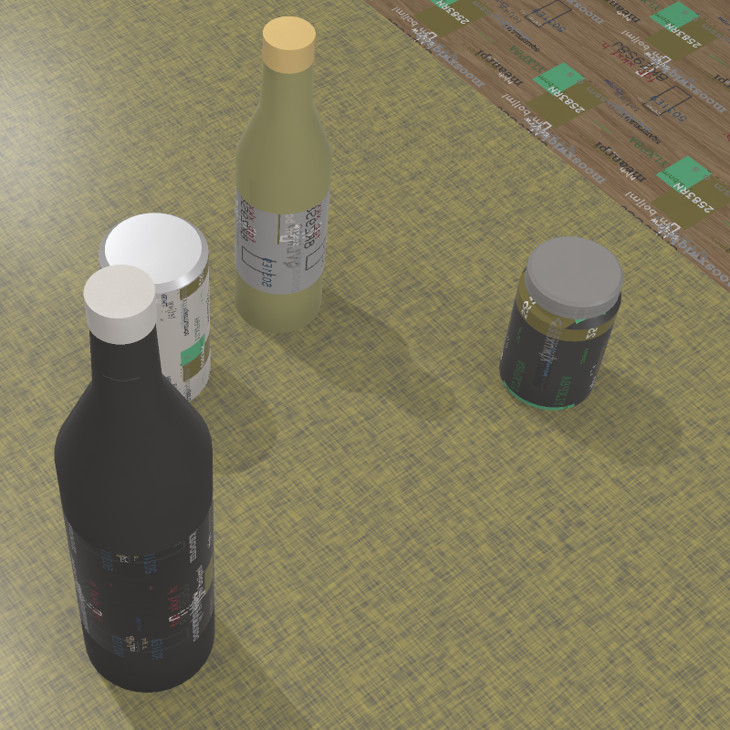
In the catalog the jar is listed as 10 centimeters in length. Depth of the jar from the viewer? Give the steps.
Real size ~ 10.0 cm (as stated)
Endpoints: (533, 406), (586, 239)
Size in the image = sqrt((586 - 533)**2 + (406 - 239)**2) = 175 px
Focal length ~ 1440 px
Depth = focal length * real size / size in the image = 1440 * 10.0 / 175 = 82.3 cm
